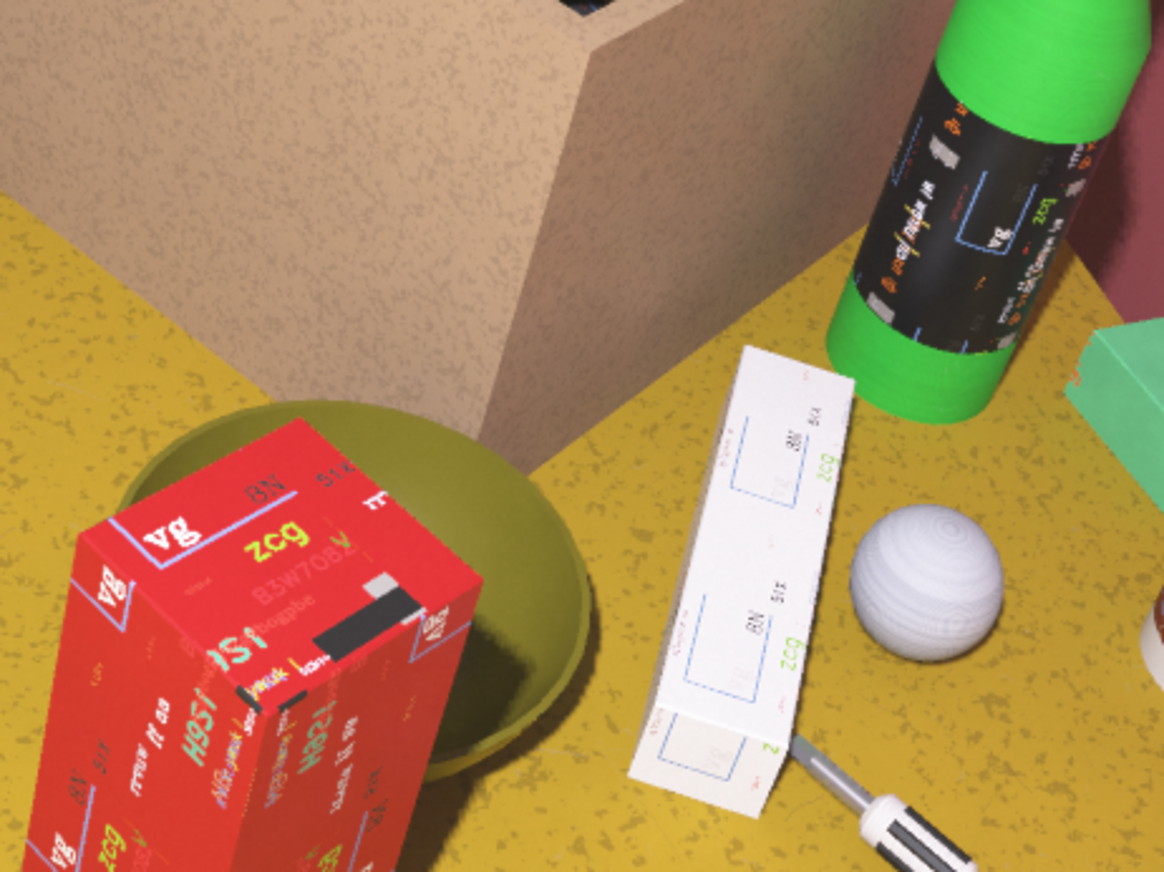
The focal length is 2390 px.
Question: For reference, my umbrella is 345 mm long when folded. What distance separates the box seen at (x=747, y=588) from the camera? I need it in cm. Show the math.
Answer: Physical size ≈ 4.8 cm
Opposite edges: (683, 564), (815, 598)
Size in the image = √((815 − 683)² + (598 − 564)²) = 136 px
Depth = focal length × physical size ÷ size in the image = 2390 × 4.8 ÷ 136 = 84.4 cm
